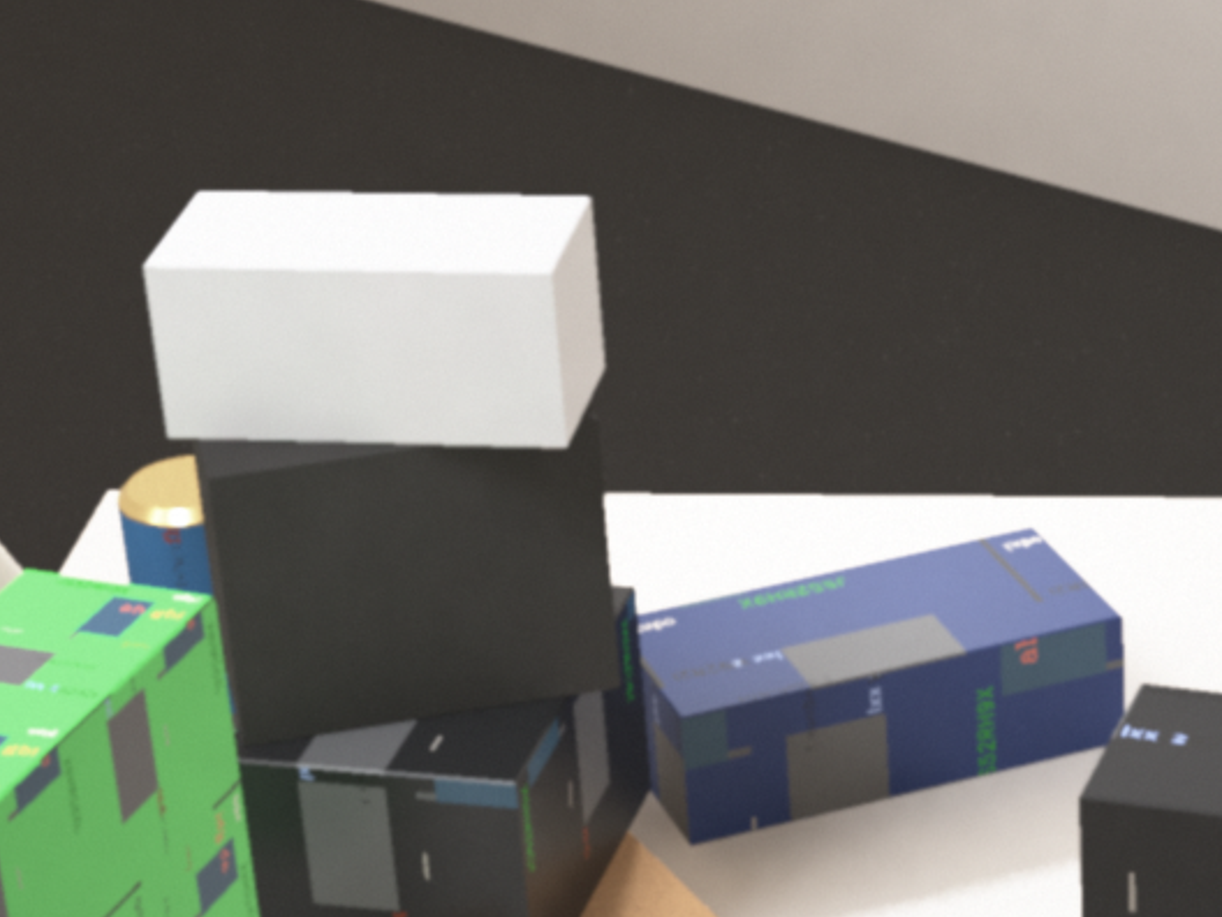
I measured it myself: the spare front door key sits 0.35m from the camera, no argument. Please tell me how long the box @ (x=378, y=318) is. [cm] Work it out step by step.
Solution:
Distance from the camera ≈ 131.2 cm
Endpoints: (150, 316), (599, 322)
Apparent size = sqrt((599 - 150)^2 + (322 - 316)^2) = 449 px
Focal length ≈ 4110 px
True size = distance from the camera * apparent size / focal length = 131.2 * 449 / 4110 = 14.3 cm
